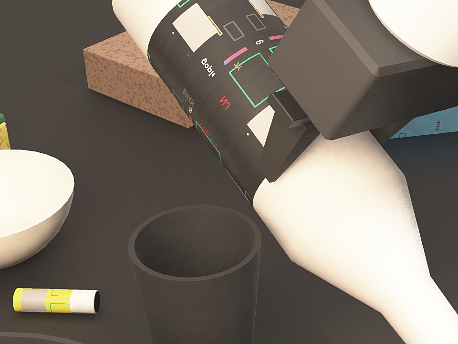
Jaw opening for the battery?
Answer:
It measures about 0.6 inches.
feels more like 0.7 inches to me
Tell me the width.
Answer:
About 0.6 inches across.
